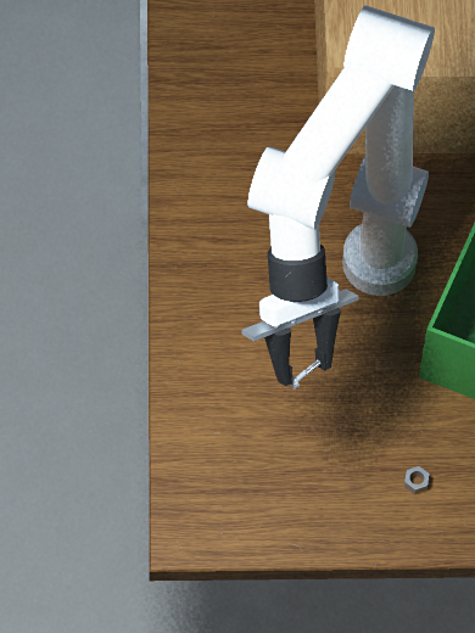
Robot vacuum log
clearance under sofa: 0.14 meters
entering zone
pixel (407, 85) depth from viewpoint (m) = 2.9
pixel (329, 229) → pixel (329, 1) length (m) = 0.3
